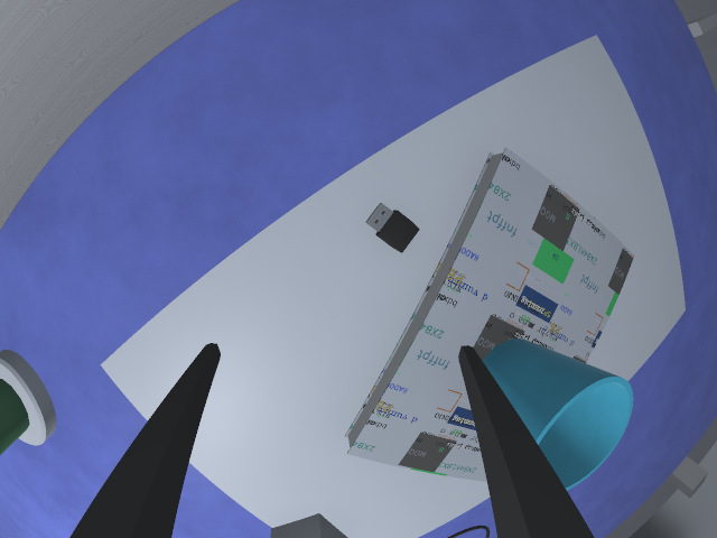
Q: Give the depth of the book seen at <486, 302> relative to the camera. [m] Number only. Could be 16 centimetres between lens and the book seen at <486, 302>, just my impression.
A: 0.185
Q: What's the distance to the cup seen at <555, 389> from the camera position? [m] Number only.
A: 0.124
